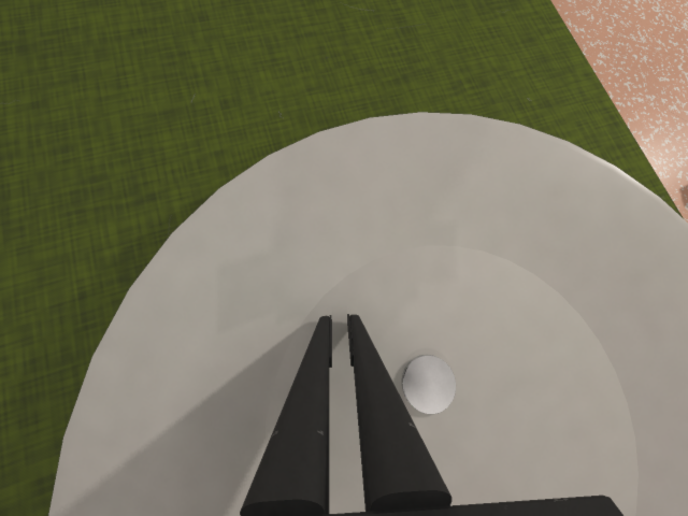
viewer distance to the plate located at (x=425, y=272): 4 inches
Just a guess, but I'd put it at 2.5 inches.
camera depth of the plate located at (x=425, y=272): 4 inches
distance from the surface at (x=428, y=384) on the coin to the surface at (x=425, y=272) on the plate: 1.6 inches
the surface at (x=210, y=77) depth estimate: 4.6 inches
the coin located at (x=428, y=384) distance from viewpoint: 3.6 inches
